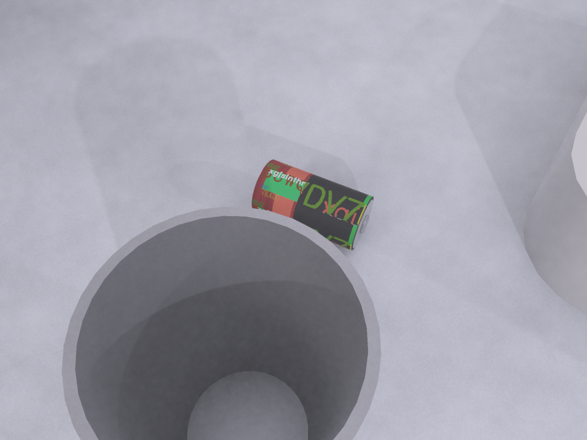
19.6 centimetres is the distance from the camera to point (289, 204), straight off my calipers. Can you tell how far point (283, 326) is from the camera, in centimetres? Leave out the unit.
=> 15
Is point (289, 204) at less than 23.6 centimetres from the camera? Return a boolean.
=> true
